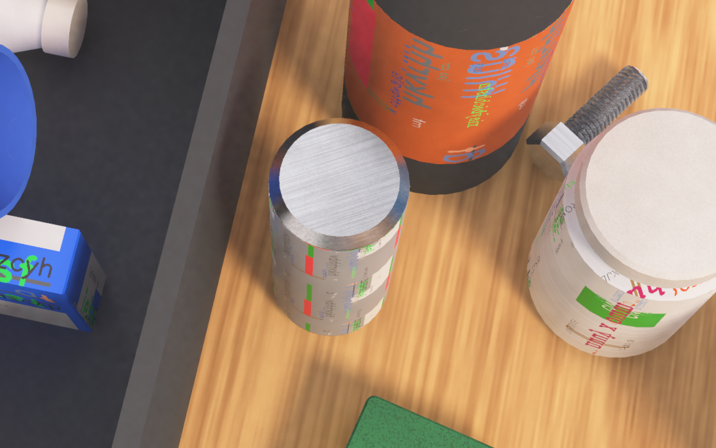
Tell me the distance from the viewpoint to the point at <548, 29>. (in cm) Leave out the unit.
53.7

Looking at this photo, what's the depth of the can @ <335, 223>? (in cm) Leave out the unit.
52.8

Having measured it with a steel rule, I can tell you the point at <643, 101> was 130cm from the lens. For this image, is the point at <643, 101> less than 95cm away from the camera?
no

